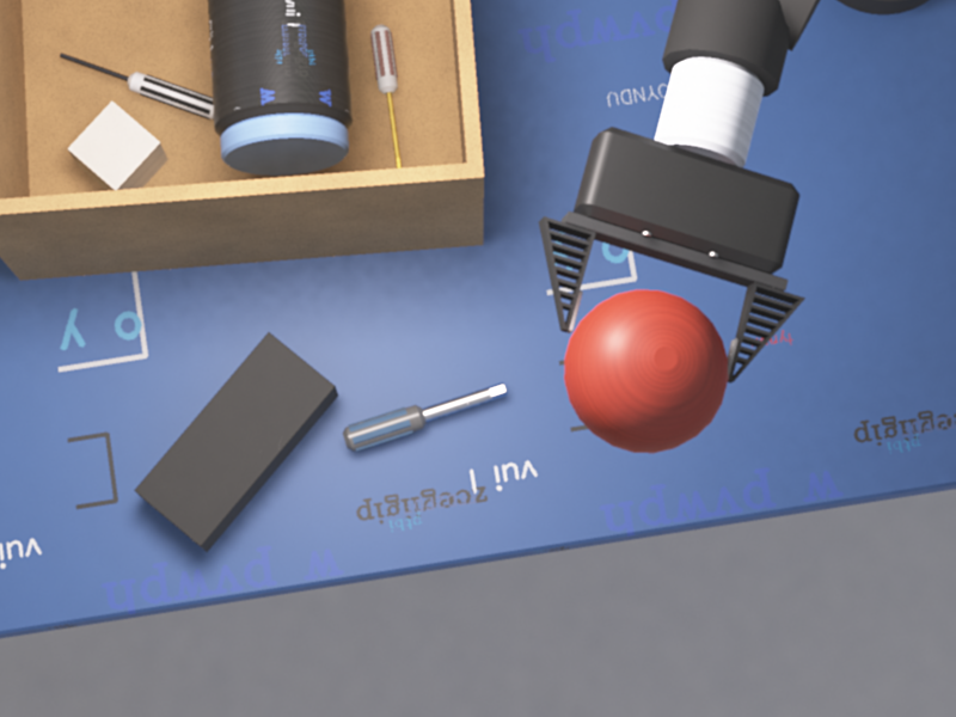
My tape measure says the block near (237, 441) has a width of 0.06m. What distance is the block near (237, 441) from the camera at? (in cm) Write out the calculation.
Real span = 6.0 cm (given)
Edge pixels: (202, 411), (273, 471)
Span in the image = sqrt((273 - 202)**2 + (471 - 411)**2) = 93 px
Focal length ~ 2400 px
Distance = focal length * real span / span in the image = 2400 * 6.0 / 93 = 154.8 cm
